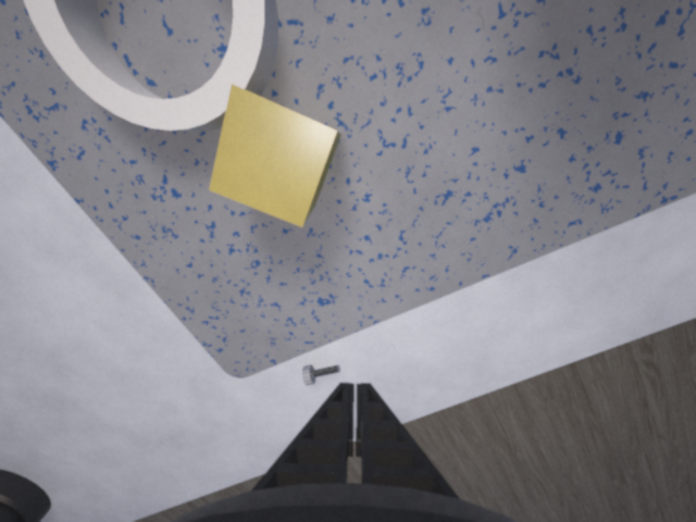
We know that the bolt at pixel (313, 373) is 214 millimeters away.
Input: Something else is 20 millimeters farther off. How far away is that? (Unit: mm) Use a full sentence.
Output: Going by the figure you gave, it's 234 millimeters.
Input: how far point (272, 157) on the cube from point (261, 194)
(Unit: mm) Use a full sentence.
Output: Point (272, 157) on the cube and point (261, 194) are 17 millimeters apart.
